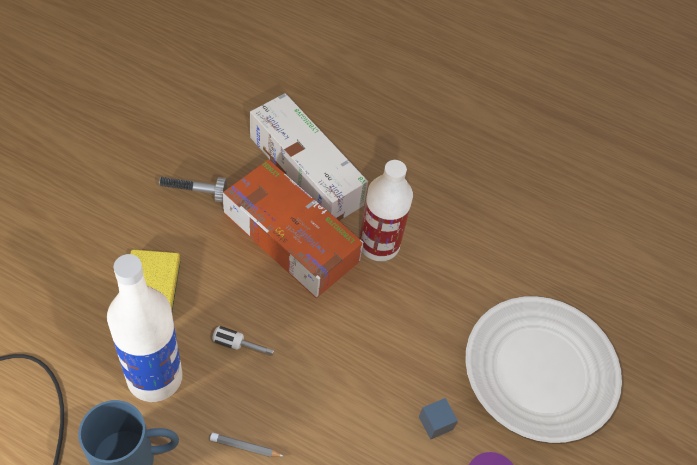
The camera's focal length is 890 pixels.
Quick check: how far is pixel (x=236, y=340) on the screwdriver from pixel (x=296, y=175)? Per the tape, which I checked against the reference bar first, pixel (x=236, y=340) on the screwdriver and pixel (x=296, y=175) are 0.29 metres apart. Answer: Based on your figure, 0.29 metres.
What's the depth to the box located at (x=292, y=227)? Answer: That's 1.303 metres.
